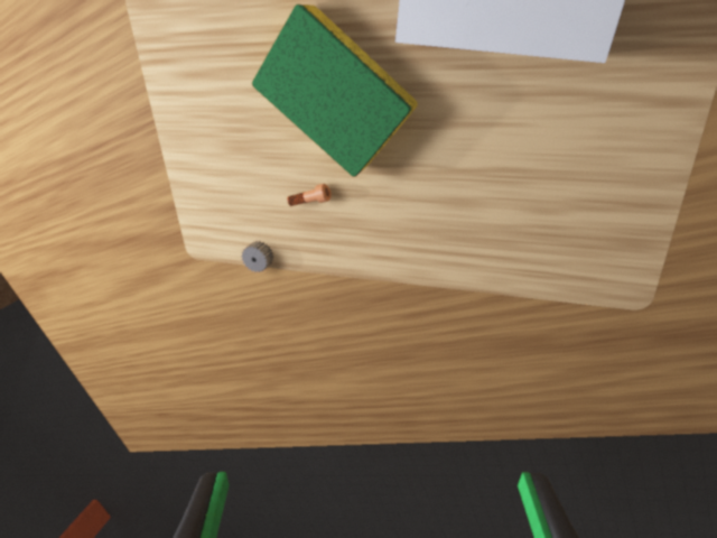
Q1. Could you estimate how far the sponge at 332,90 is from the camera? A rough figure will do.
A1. 0.33m

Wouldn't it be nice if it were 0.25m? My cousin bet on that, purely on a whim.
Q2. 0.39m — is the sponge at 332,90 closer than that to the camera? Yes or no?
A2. yes

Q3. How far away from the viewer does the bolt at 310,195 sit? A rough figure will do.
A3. 0.39m

